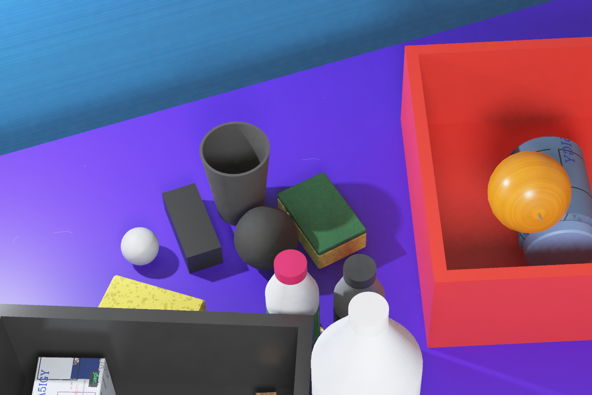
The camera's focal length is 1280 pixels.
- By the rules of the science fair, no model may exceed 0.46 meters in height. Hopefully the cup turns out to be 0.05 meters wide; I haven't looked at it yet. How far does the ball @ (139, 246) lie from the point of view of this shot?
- Maybe 1.32 meters.
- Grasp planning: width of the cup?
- It measures about 0.07 meters.
